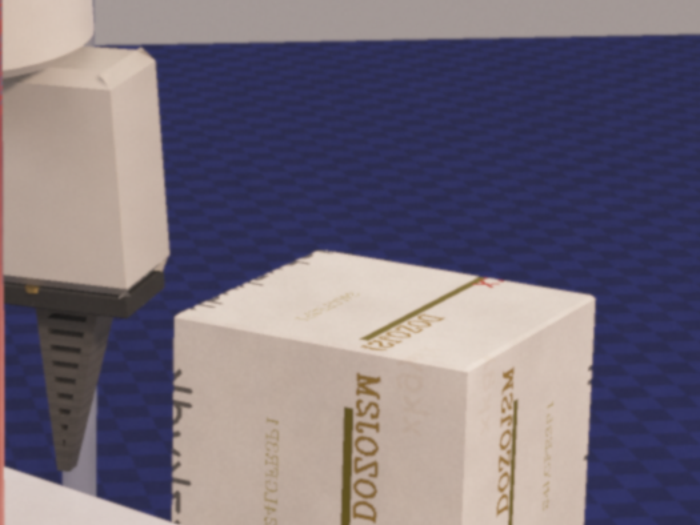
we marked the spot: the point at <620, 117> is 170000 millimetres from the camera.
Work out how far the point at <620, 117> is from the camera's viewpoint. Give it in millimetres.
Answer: It looks closer to 4594 millimetres, so I'd double-check that 170000 millimetres.
